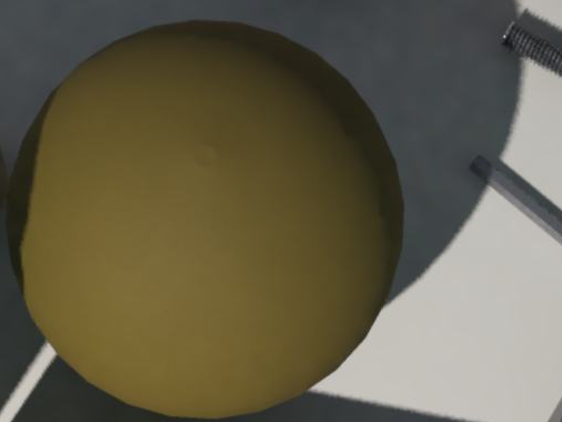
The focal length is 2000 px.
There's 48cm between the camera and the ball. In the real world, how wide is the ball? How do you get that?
Distance = 48.0 cm, as given
Edges: (21, 292), (388, 145)
Size in pixels = sqrt((388 - 21)**2 + (292 - 145)**2) = 395 px
Real size = distance * size in pixels / focal length = 48.0 * 395 / 2000 = 9.5 cm
